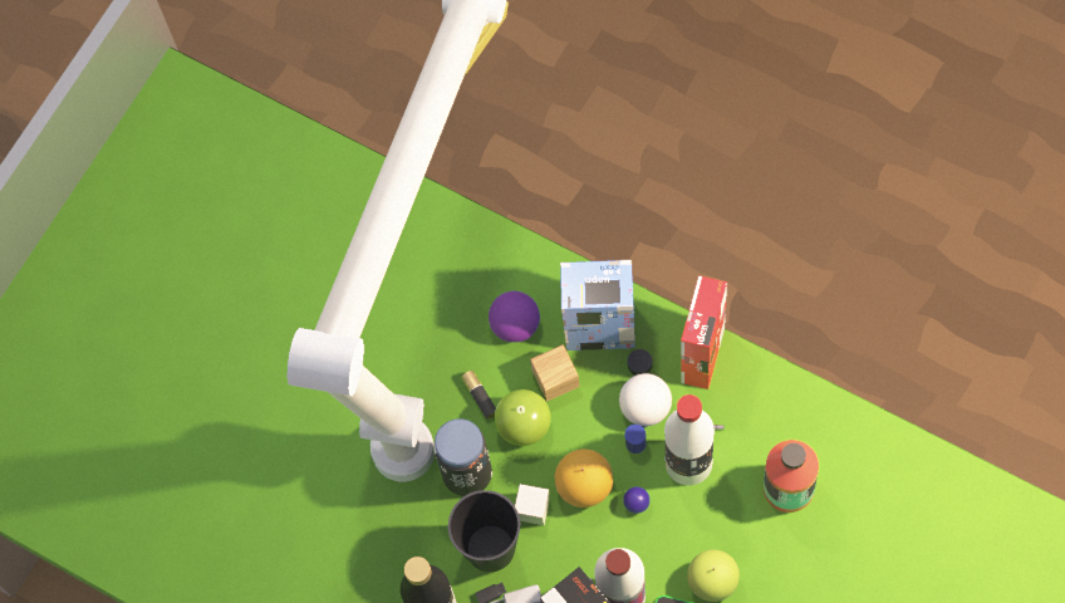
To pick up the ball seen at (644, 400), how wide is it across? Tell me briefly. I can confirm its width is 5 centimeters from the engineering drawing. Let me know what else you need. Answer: 5 centimeters
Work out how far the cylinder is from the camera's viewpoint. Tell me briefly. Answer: 247 centimeters from the camera.
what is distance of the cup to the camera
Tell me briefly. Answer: 248 centimeters.
